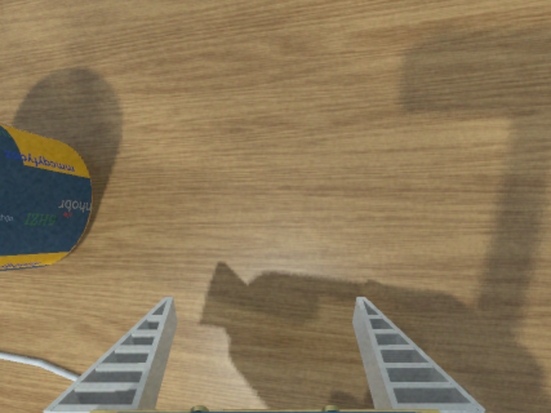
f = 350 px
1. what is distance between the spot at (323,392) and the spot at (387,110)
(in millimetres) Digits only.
130
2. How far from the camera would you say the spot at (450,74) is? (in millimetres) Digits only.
154
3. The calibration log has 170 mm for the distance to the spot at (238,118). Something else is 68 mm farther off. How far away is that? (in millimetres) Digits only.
238
